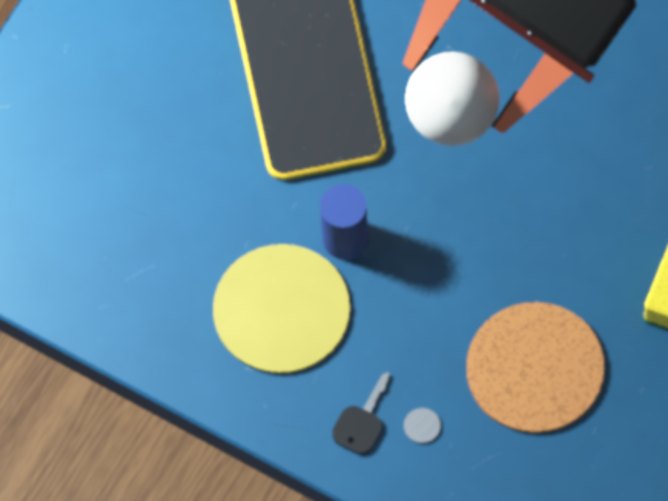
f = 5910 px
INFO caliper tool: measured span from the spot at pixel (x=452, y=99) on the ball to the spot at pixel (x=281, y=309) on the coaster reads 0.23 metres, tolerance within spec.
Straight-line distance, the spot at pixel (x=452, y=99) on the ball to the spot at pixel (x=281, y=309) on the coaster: 0.23 metres.
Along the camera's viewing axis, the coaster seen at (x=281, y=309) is 3.25 metres out.
